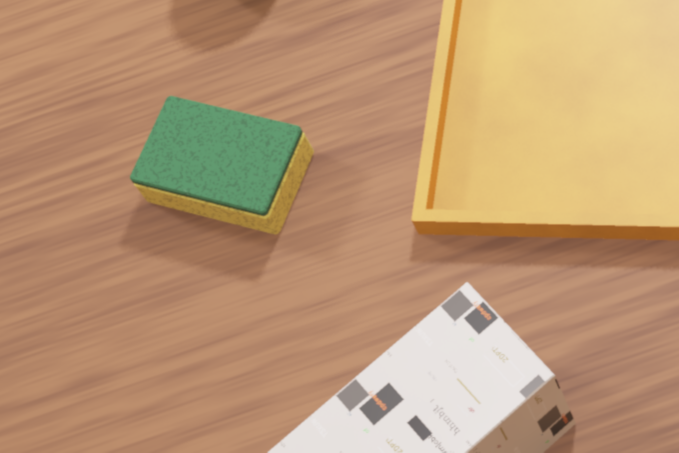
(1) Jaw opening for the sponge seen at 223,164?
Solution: 0.062 meters or so.
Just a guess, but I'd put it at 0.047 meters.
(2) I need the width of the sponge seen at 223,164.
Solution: Probably around 0.062 meters.
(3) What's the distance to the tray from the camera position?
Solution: The tray sits about 1.177 meters away.
